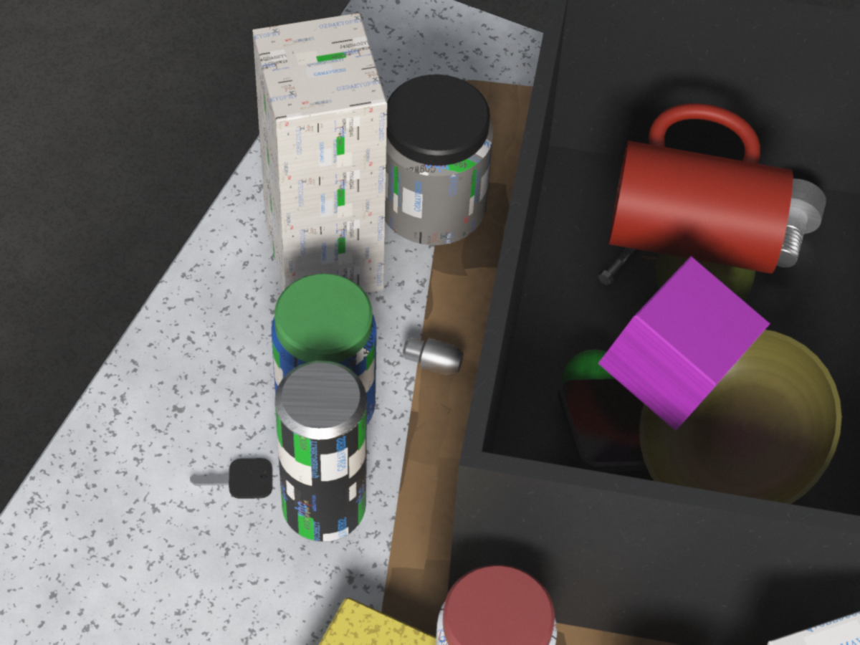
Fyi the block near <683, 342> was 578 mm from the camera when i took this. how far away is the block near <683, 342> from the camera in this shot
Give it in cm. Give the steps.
Depth ≈ 57.8 cm (as stated)
No estimate is needed, so the answer is 57.8 cm.
